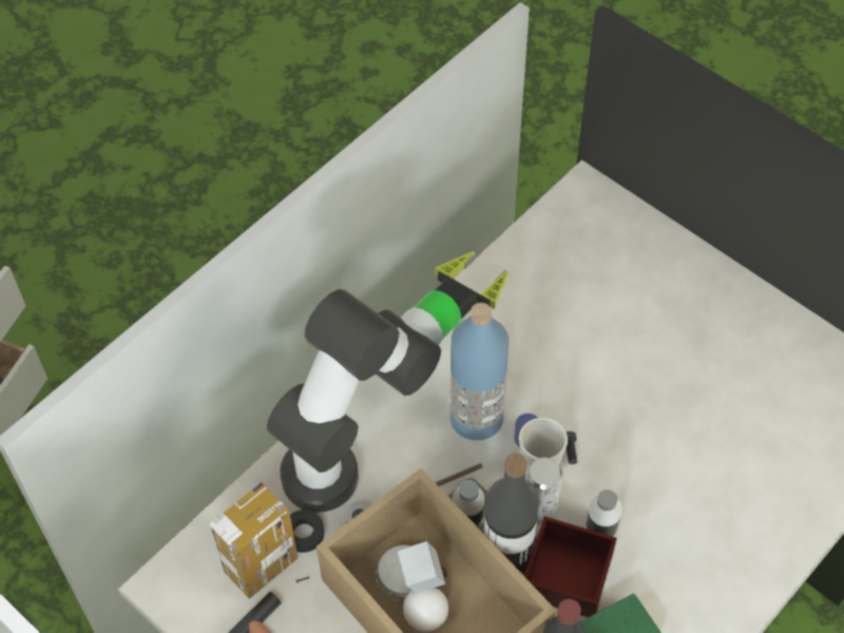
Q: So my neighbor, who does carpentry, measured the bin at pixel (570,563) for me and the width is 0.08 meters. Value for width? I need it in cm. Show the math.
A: Physical size ≈ 8.0 cm, as given
No estimate is needed, so the answer is 8.0 cm.
